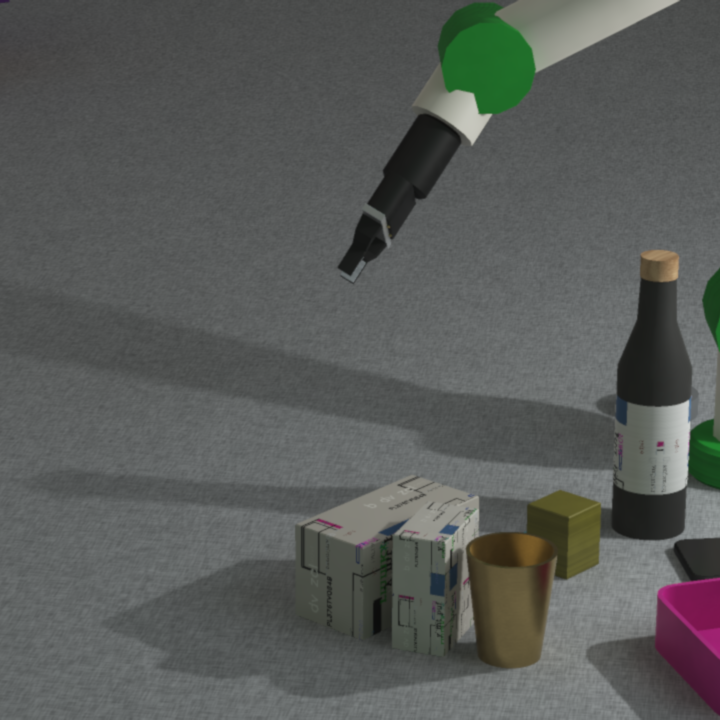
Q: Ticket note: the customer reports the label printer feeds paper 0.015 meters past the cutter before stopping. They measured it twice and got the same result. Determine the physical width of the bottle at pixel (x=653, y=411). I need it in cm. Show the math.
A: Distance from the camera ≈ 206.8 cm
Opposite edges: (616, 393), (690, 396)
Span in pixels = √((690 − 616)² + (396 − 393)²) = 74 px
Focal length ≈ 2600 px
True span = distance from the camera × span in pixels ÷ focal length = 206.8 × 74 ÷ 2600 = 5.9 cm
